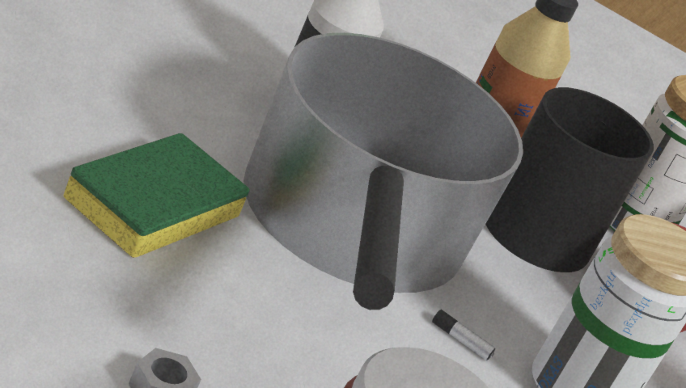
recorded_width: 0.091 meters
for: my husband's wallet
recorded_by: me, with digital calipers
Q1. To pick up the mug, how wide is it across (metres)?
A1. 0.08

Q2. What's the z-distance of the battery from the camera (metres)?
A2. 1.01

